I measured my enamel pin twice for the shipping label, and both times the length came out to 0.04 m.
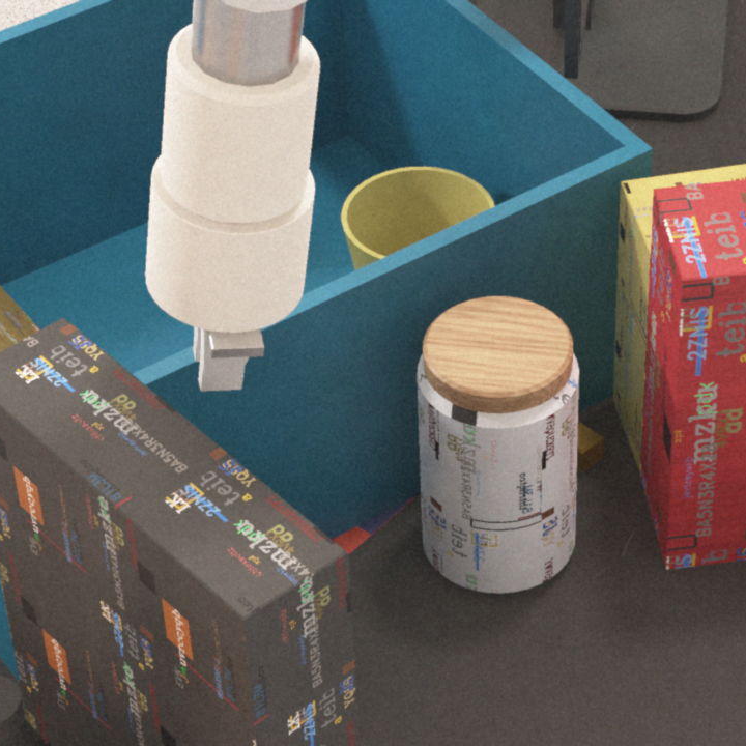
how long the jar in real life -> 0.16 m
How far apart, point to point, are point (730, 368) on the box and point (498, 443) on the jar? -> 0.12 m
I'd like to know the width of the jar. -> 0.08 m
